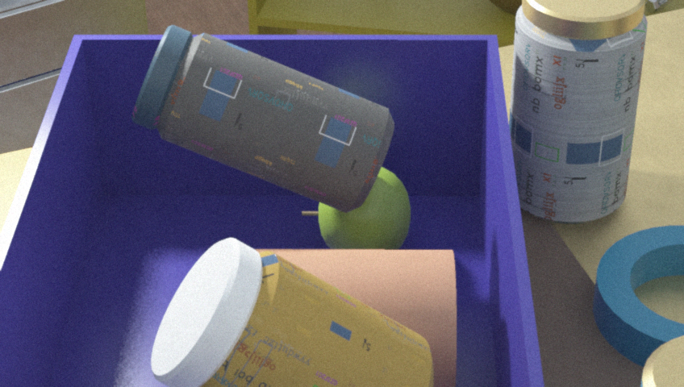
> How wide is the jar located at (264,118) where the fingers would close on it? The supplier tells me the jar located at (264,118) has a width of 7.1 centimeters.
7.1 centimeters
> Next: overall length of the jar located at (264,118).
15.5 centimeters
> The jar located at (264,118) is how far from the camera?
86.8 centimeters
